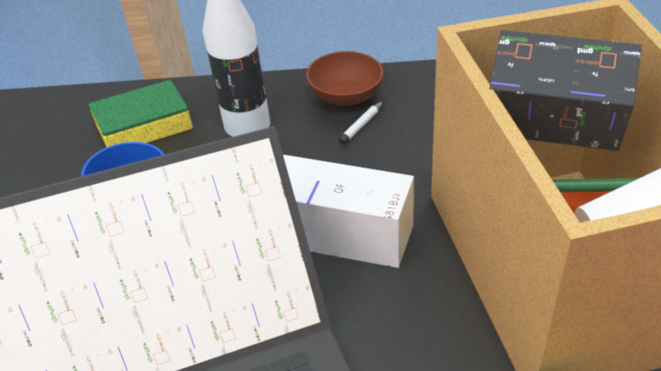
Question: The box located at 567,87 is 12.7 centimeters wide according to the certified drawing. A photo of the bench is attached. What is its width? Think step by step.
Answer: Real span: about 12.7 cm (your figure)
Answer: 12.7 cm
